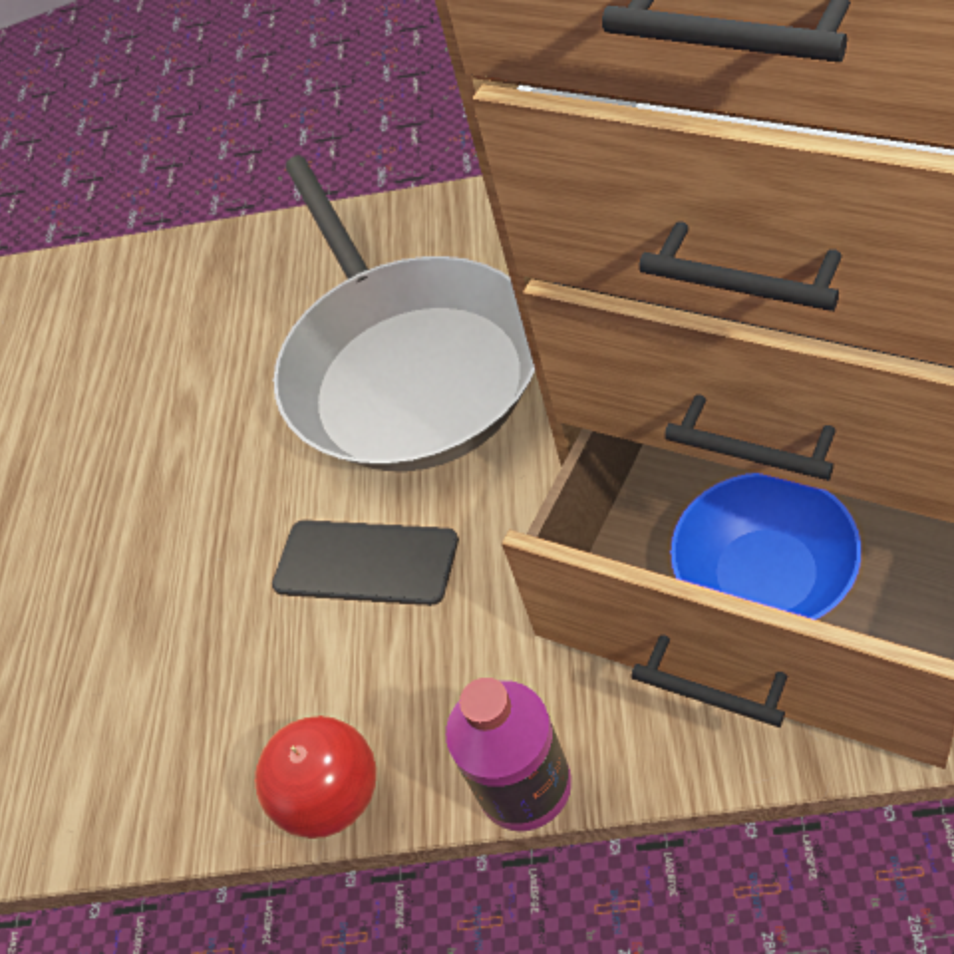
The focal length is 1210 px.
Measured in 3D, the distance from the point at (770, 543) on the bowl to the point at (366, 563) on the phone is 322mm.
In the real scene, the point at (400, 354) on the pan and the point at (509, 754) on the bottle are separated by 476mm, point to point.
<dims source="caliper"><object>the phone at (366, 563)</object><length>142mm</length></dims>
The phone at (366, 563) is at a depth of 973mm.
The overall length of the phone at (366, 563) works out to 142mm.
